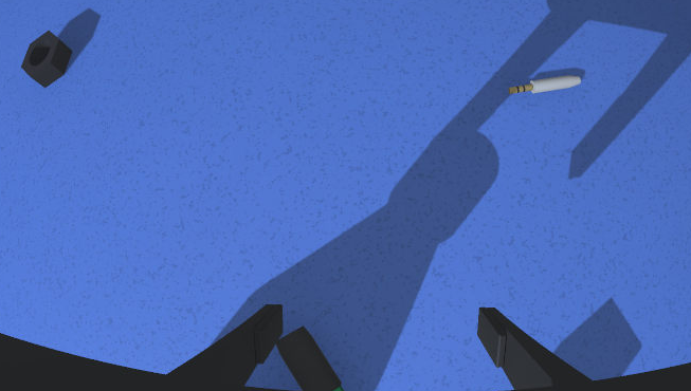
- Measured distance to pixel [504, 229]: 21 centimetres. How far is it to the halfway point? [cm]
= 10.5
